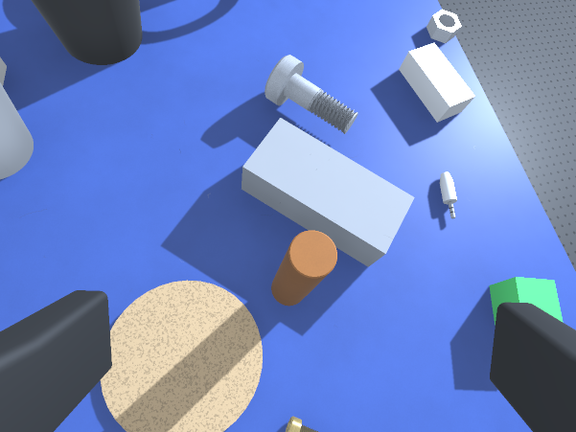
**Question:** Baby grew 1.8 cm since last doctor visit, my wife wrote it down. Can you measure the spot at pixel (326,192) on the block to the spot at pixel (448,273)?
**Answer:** approximately 11.5 cm

